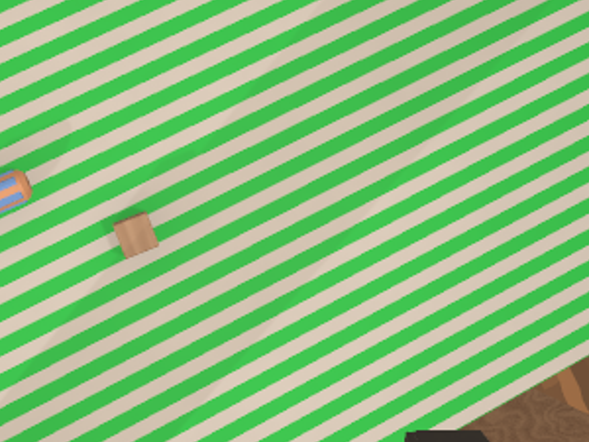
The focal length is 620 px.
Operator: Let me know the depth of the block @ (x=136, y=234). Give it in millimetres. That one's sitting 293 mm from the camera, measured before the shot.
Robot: 293 mm.
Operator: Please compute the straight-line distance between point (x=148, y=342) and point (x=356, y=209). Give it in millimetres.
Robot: Approximately 132 mm.
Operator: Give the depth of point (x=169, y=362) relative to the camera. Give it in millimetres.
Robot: Approximately 319 mm.
